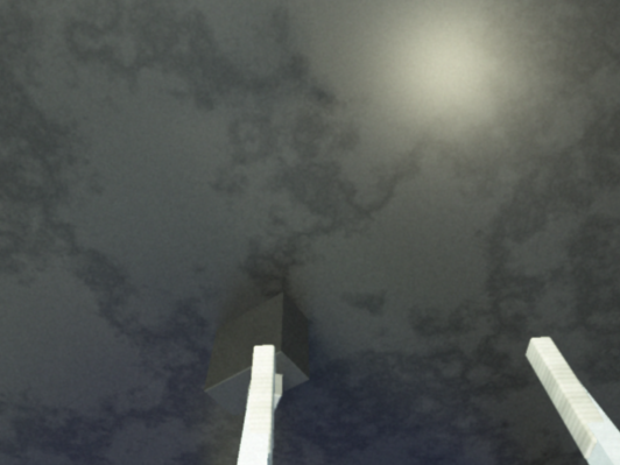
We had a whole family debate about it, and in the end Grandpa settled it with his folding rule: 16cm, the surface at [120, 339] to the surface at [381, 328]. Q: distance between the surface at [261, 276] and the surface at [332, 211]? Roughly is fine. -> Approximately 6cm
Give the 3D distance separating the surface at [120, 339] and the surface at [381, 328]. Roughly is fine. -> 16cm
